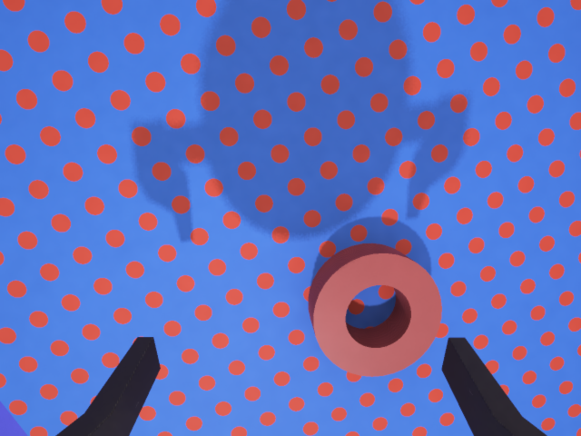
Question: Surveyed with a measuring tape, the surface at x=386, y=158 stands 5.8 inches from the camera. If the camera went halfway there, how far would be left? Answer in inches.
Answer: 2.9 inches

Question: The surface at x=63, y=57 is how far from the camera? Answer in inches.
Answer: About 5.1 inches

